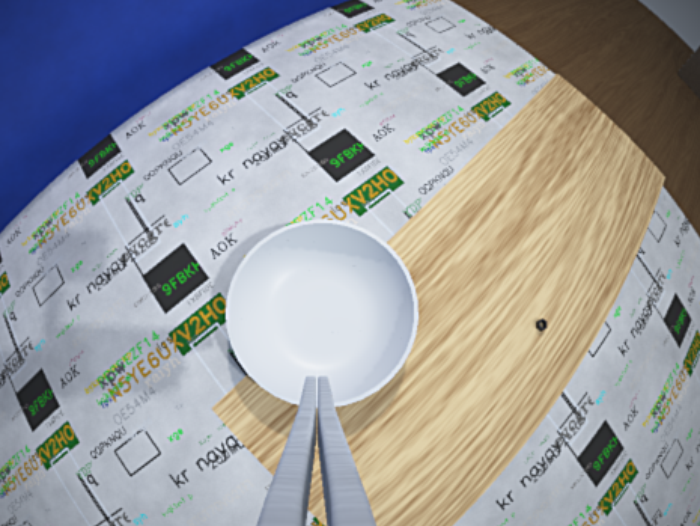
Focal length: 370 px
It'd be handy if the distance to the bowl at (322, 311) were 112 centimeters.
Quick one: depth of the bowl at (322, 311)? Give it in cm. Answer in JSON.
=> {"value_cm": 28.7}
